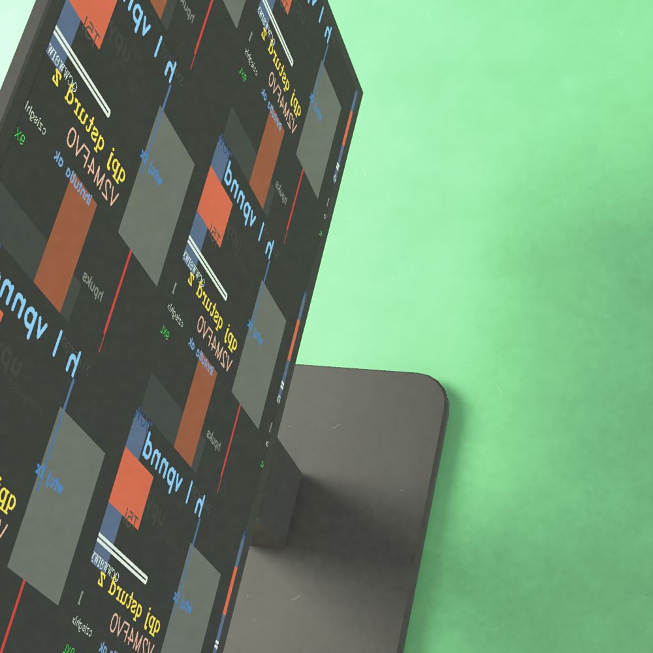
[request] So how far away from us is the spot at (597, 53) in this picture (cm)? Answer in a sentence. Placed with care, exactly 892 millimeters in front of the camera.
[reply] The stated value is 89.2 cm.
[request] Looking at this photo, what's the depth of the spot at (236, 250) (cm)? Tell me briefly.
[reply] 66.2 cm from the camera.
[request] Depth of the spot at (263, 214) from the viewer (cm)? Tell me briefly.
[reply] 69.1 cm.
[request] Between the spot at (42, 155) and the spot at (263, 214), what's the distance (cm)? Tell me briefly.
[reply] 20.9 cm
